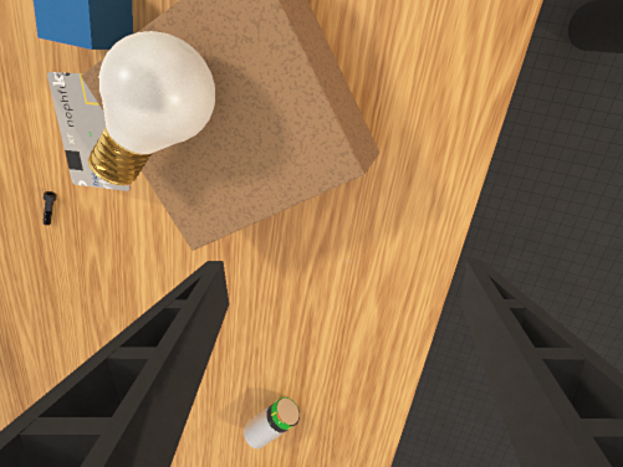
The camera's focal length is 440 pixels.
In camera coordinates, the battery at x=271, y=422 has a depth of 376 millimetres.
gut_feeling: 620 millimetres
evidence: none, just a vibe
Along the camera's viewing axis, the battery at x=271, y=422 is 376 millimetres out.
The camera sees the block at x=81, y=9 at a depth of 264 millimetres.
